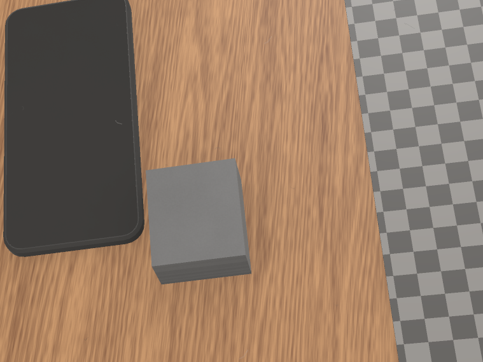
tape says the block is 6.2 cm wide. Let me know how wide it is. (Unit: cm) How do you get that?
Real size = 6.2 cm (as stated)
No estimate is needed, so the answer is 6.2 cm.
